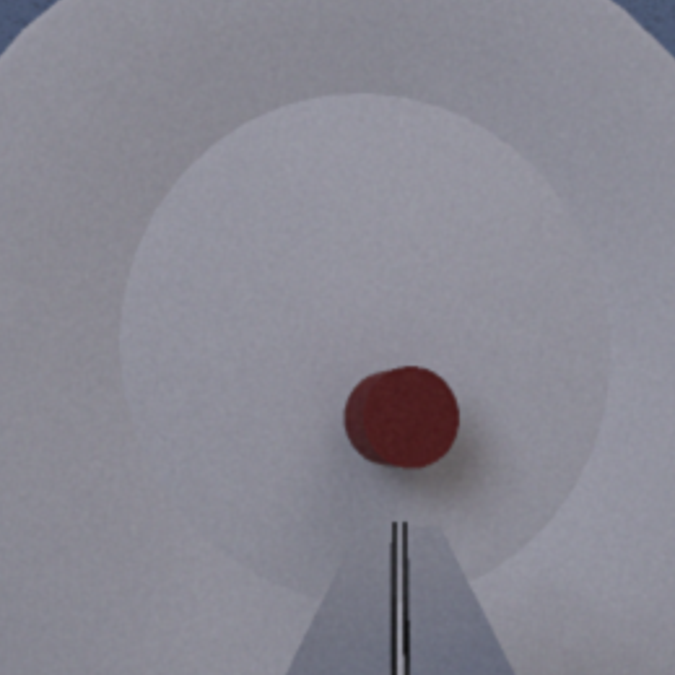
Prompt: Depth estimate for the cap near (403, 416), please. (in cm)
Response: 23.2

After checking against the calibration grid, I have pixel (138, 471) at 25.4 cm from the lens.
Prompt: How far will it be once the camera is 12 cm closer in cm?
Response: 13.4

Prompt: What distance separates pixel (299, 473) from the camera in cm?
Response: 26.4

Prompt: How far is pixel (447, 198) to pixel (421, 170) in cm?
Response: 1.2

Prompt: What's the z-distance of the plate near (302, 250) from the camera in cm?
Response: 27

